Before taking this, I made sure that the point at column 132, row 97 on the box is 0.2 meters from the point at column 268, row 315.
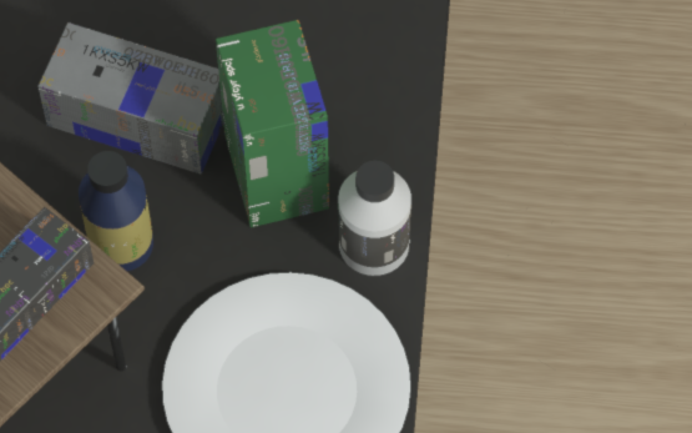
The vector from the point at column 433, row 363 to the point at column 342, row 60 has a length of 0.7 meters.
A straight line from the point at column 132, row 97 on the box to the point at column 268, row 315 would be 0.2 meters long.
